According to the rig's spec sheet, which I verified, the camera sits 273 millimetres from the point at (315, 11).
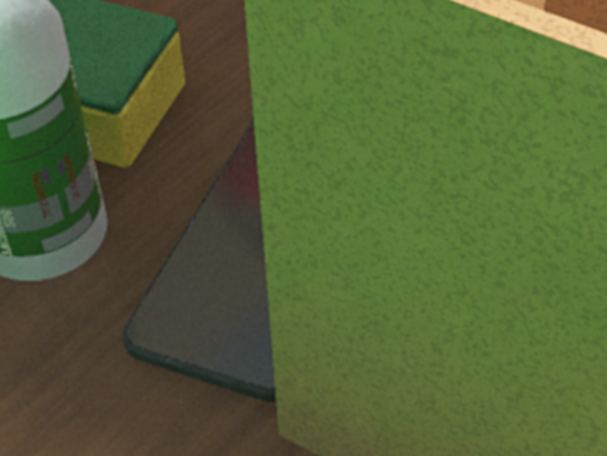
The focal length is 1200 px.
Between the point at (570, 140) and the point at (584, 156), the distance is 5 millimetres.
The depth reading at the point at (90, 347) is 461 millimetres.
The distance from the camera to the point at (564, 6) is 480 millimetres.
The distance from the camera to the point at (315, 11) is 273 millimetres.
